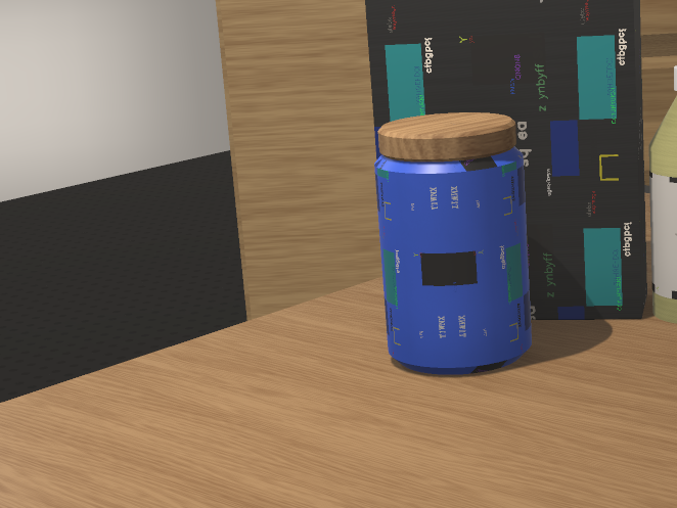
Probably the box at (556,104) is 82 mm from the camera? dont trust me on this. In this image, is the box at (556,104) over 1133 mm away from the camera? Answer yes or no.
no
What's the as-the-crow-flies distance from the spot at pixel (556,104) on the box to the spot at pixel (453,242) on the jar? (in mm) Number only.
131
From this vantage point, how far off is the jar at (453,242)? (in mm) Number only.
825
